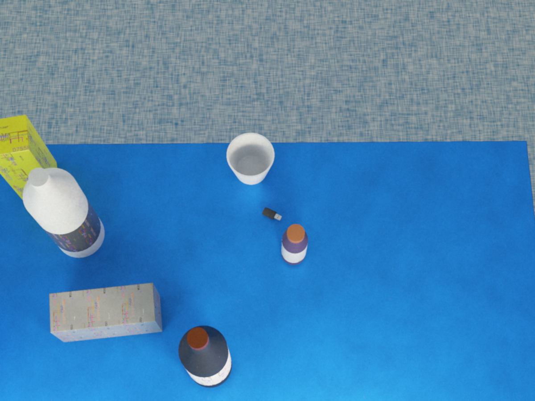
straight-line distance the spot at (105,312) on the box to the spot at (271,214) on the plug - 35 centimeters.
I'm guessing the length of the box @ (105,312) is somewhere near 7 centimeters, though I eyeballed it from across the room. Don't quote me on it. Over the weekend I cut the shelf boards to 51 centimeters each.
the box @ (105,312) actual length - 18 centimeters.
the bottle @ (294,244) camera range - 147 centimeters.
